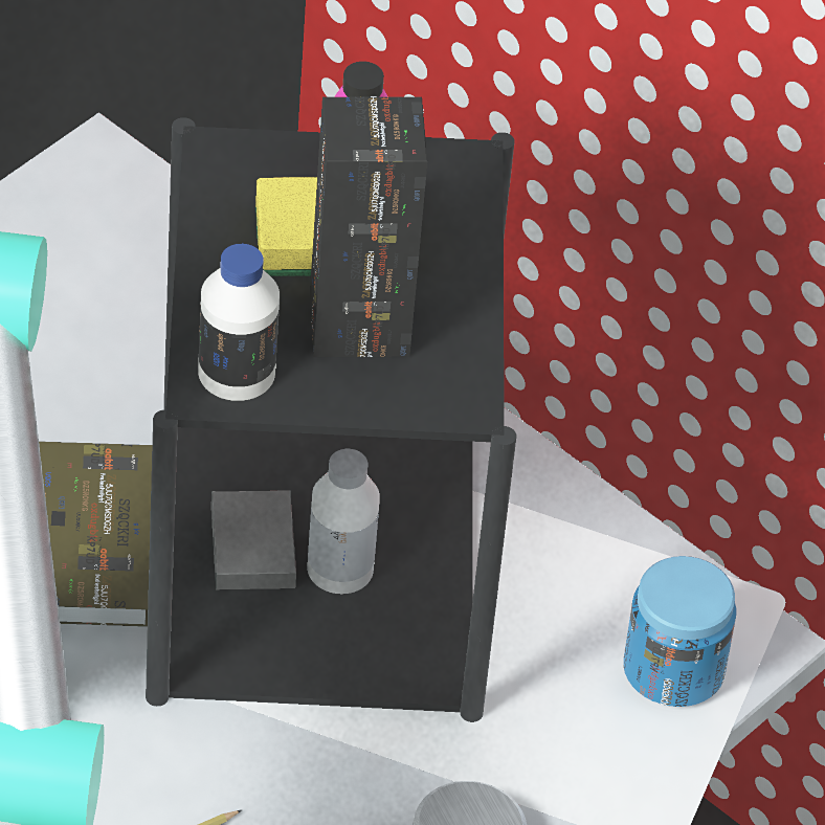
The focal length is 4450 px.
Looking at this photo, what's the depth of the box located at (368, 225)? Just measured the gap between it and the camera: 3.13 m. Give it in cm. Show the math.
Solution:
Distance from the camera ≈ 313.0 cm (your figure)
There's nothing to calculate: the depth is 313.0 cm.
